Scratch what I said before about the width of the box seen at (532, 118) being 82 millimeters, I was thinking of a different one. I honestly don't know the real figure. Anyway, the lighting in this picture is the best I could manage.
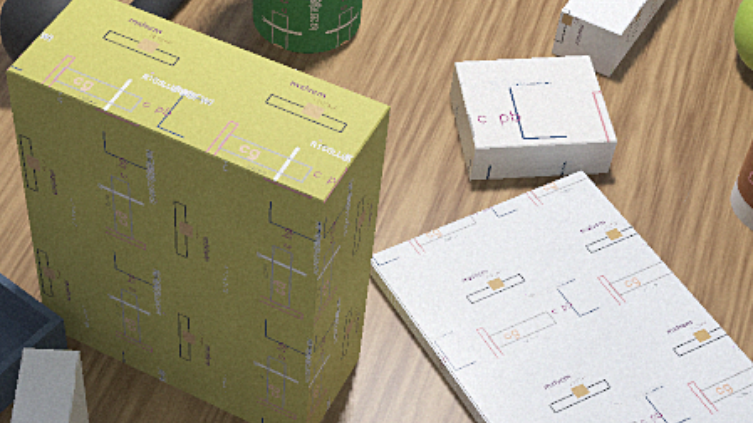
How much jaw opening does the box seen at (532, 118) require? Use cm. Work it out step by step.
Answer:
Depth: about 89.3 cm
Edge pixels: (456, 121), (607, 113)
Span in the image = sqrt((607 - 456)^2 + (121 - 113)^2) = 151 px
Focal length: about 1490 px
Real span = depth * span in the image / focal length = 89.3 * 151 / 1490 = 9.0 cm
